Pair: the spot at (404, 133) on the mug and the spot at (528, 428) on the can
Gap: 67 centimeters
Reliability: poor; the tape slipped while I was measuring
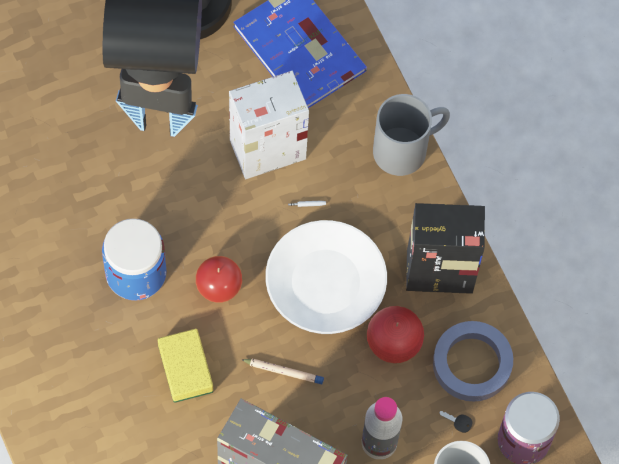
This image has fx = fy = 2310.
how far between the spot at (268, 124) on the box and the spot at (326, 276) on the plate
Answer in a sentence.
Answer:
They're about 25 centimeters apart.
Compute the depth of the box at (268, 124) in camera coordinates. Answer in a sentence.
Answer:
That's 322 centimeters.
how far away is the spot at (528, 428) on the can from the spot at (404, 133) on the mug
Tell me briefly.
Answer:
About 52 centimeters apart.
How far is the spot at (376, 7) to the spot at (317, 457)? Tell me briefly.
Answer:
approx 143 centimeters
